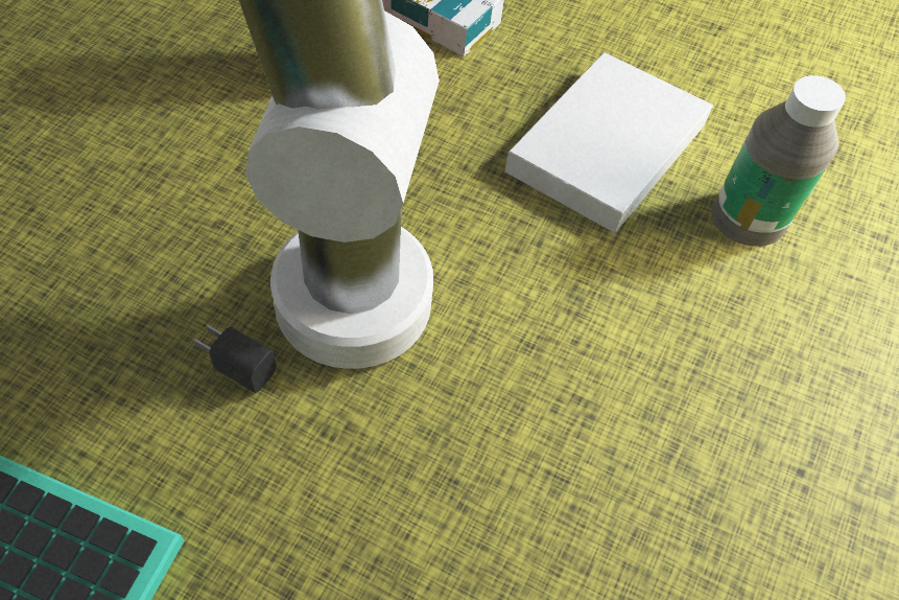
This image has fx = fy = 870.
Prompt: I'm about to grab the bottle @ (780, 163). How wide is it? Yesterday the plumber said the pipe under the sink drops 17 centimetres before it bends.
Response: Looks like 5.2 centimetres.

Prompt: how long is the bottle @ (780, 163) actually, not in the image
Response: I'd say 12 centimetres.

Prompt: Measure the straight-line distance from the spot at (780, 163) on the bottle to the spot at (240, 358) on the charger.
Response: About 35.9 centimetres apart.

